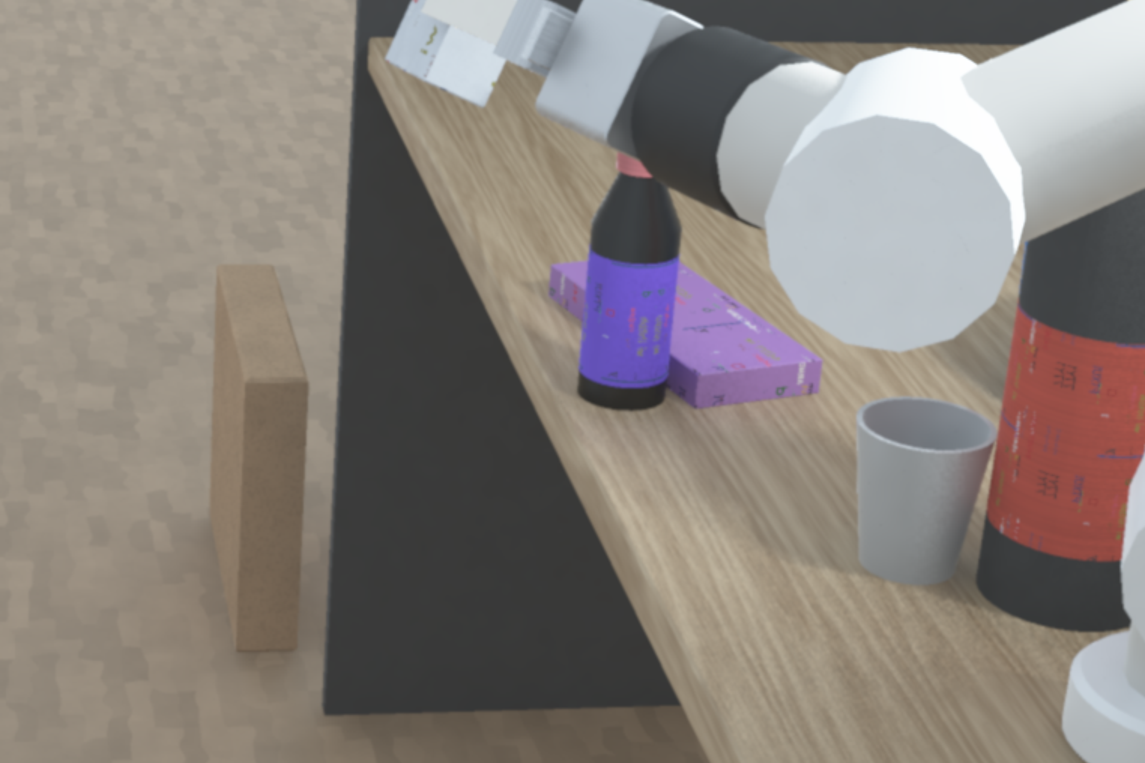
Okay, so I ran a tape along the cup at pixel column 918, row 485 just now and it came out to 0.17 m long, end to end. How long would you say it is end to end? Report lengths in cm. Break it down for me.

True span: about 17.0 cm (your figure)
So the length is 17.0 cm.
